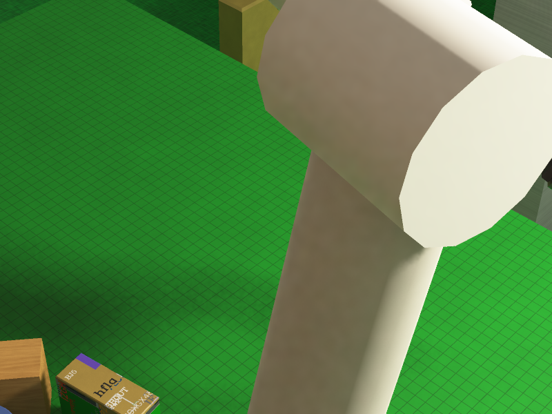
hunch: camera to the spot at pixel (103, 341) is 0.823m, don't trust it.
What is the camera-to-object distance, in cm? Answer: 95.3 cm
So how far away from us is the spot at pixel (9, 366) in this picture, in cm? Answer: 84.7 cm
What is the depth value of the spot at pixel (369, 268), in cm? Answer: 51.1 cm
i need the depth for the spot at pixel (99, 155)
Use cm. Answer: 115 cm
